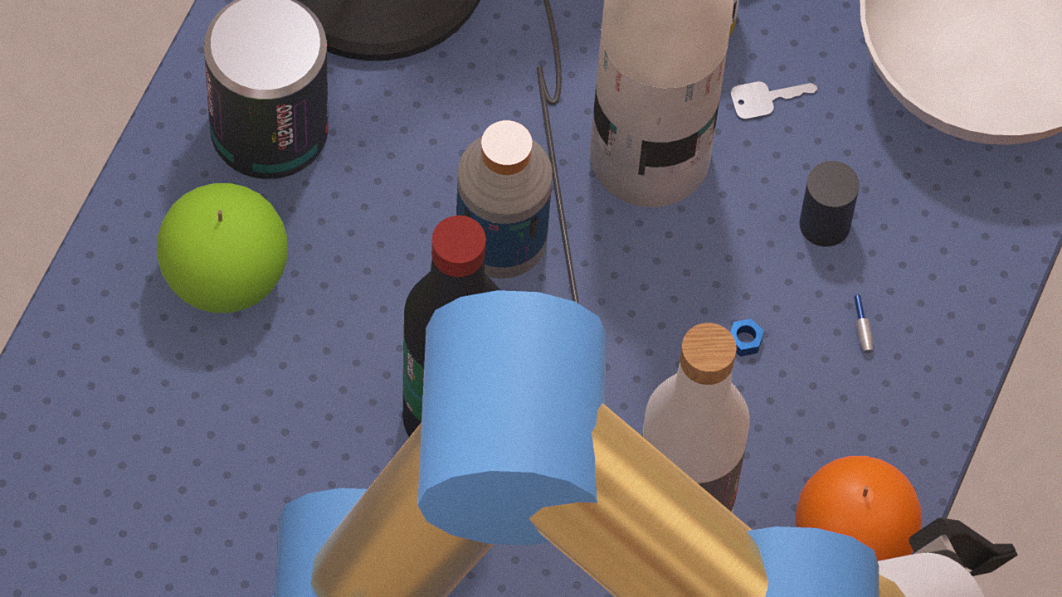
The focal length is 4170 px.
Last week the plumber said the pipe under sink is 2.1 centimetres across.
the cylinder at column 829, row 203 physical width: 3 centimetres
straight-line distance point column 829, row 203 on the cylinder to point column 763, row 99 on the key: 12 centimetres
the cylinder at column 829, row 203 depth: 254 centimetres
